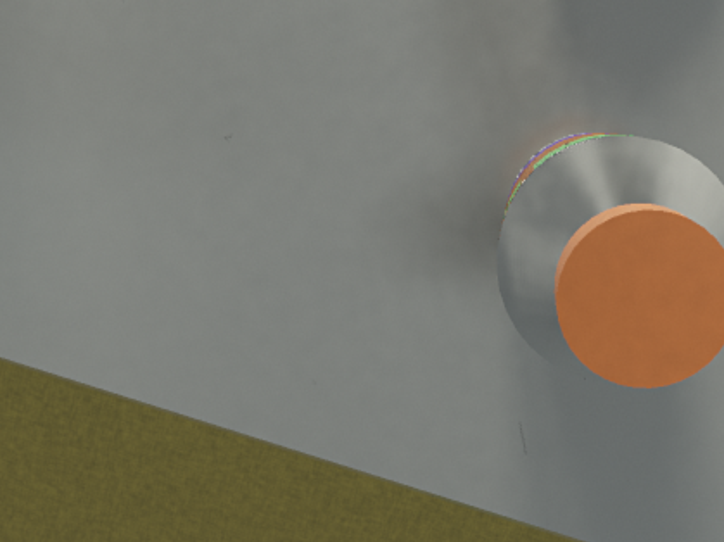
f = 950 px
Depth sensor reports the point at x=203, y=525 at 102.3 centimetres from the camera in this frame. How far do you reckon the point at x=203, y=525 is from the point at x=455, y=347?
It comes to 81.3 centimetres.
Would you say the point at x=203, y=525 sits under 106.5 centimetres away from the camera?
Yes
